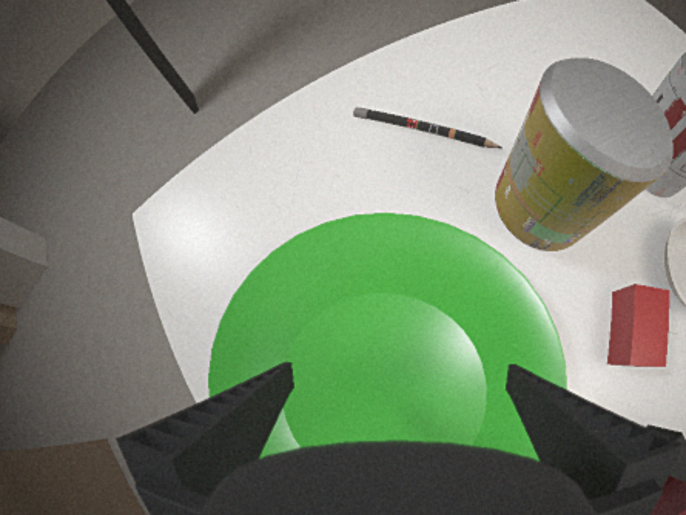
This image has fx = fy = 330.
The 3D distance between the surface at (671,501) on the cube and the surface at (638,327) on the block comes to 0.112 metres.
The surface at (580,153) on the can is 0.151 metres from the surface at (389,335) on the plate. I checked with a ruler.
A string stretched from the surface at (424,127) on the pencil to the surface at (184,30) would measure 2.554 metres.
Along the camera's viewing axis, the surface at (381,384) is 0.195 metres out.
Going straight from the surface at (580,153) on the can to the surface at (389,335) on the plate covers 0.151 metres.
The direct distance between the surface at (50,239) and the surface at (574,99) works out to 2.463 metres.
